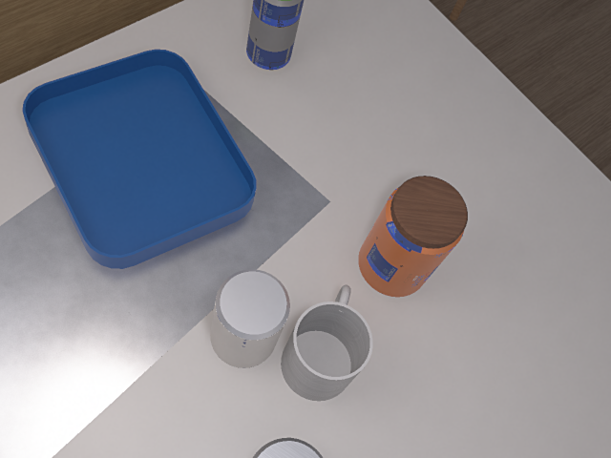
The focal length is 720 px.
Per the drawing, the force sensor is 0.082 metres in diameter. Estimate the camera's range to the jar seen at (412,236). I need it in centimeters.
roughly 72.4 cm
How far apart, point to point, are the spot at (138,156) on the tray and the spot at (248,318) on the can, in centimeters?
roughly 29.2 cm
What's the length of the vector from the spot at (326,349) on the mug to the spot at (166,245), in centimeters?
roughly 21.7 cm
